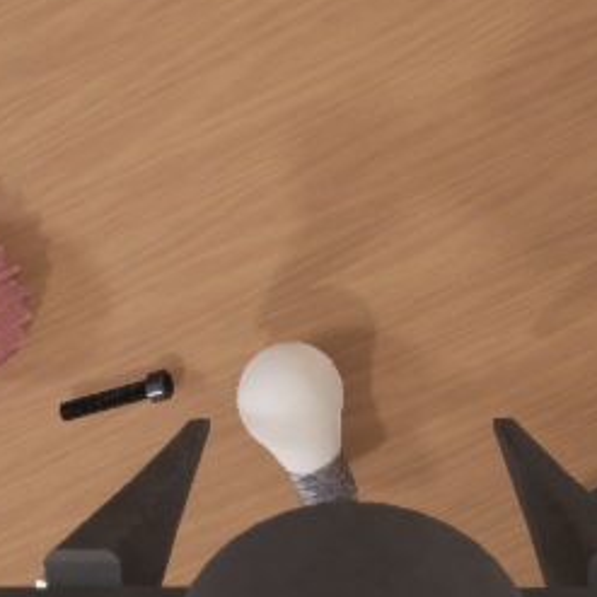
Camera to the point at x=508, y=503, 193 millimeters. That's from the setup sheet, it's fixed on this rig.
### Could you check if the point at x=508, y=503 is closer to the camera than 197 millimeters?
yes

